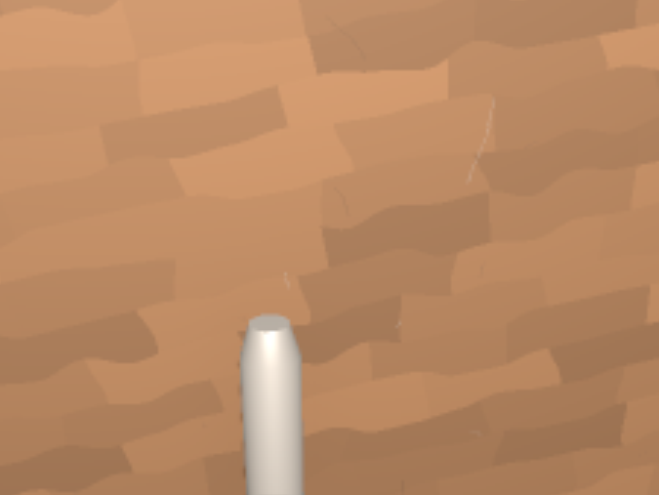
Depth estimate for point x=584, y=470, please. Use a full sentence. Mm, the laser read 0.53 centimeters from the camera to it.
I think there's been a mix-up: it looks like 21.1 centimeters, not 0.53 centimeters.
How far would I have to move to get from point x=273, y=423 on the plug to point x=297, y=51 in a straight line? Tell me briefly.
~6.8 centimeters
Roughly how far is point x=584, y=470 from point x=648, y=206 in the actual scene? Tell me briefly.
About 6.2 centimeters, straight-line.
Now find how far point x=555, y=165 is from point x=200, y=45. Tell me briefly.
Approximately 7 centimeters.
